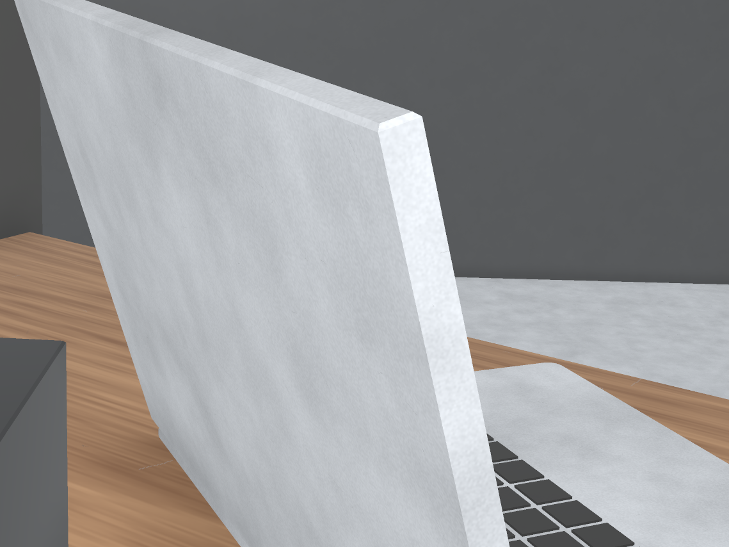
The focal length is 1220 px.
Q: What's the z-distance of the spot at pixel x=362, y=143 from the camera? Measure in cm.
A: About 19.7 cm.
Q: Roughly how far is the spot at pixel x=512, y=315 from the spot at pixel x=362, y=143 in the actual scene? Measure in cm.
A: About 272.4 cm.
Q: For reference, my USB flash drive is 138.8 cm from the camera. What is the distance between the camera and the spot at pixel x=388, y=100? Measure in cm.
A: About 303.5 cm.
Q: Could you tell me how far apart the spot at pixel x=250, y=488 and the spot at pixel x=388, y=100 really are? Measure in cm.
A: About 269.7 cm.
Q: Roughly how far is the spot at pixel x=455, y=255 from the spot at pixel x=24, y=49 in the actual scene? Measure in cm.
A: About 240.5 cm.
